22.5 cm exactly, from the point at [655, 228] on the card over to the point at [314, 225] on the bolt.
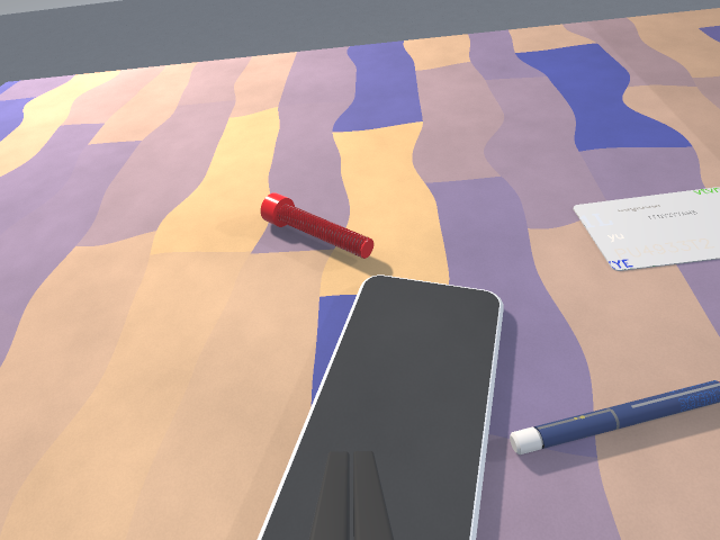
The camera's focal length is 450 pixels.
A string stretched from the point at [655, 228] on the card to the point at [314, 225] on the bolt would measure 22.5 cm.
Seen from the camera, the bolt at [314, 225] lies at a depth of 31.4 cm.
